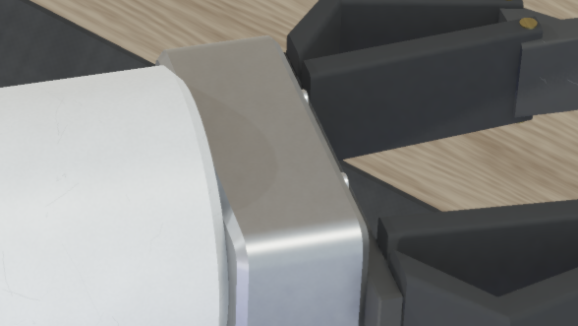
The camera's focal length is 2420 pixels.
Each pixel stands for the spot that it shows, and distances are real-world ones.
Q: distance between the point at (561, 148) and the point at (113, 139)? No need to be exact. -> 111 centimetres.
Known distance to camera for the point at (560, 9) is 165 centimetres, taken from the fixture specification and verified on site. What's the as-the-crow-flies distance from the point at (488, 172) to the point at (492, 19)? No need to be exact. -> 100 centimetres.
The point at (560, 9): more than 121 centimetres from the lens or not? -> Yes.
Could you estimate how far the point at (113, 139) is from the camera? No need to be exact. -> 55 centimetres.
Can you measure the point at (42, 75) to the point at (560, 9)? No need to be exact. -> 89 centimetres.
